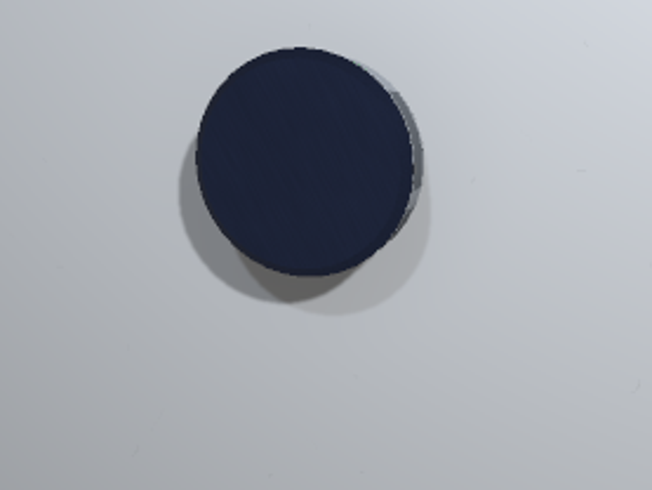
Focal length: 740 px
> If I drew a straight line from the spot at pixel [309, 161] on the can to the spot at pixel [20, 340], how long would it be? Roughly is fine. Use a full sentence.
A straight line from the spot at pixel [309, 161] on the can to the spot at pixel [20, 340] would be 18 centimetres long.
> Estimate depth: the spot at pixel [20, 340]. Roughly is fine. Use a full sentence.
Relative to the camera, the spot at pixel [20, 340] sits at a depth of 37 centimetres.
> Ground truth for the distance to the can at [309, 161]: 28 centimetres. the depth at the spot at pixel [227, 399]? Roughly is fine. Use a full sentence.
The range from the camera to the spot at pixel [227, 399] is 35 centimetres.
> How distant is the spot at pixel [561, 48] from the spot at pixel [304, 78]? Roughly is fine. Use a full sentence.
From the spot at pixel [304, 78] to the spot at pixel [561, 48] it is 10 centimetres.
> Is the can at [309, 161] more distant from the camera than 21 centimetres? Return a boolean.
true
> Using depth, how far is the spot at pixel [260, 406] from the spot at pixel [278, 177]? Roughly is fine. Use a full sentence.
A string stretched from the spot at pixel [260, 406] to the spot at pixel [278, 177] would measure 12 centimetres.
